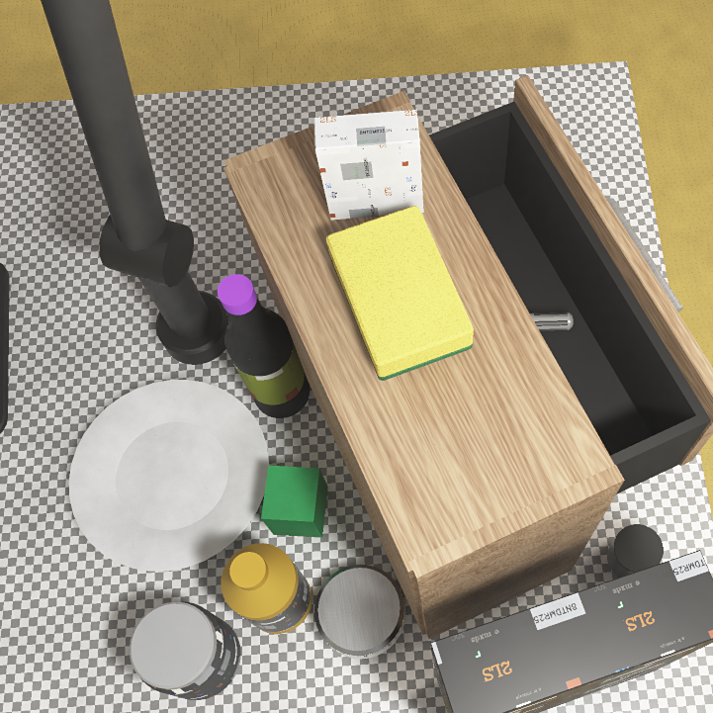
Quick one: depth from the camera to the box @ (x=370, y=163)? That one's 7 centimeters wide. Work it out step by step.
Real size = 7.0 cm (given)
Edges: (320, 168), (420, 160)
Size in pixels = sqrt((420 - 320)**2 + (168 - 160)**2) = 100 px
Focal length ~ 950 px
Distance = focal length * real size / size in pixels = 950 * 7.0 / 100 = 66.5 cm
